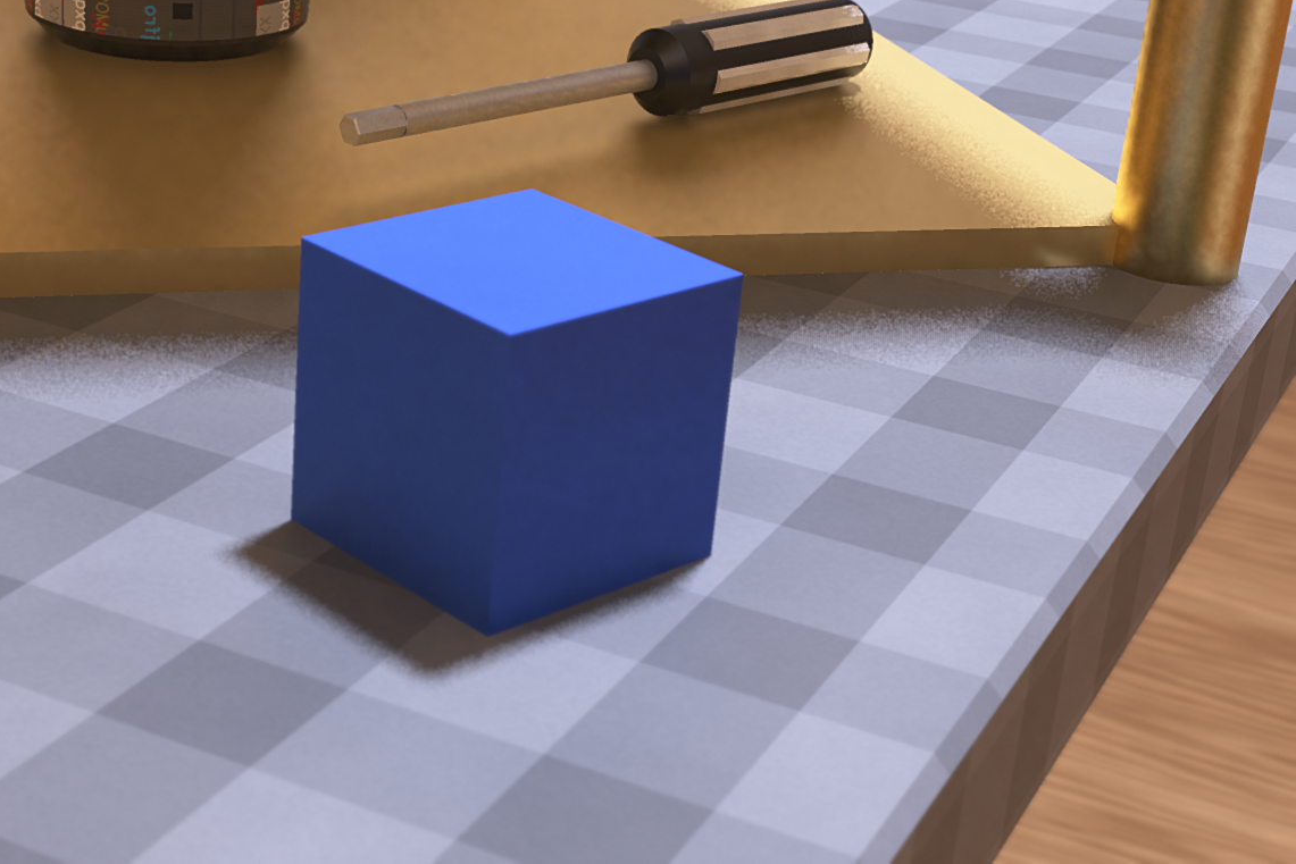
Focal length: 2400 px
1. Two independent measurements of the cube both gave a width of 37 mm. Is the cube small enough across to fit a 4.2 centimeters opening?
Yes.
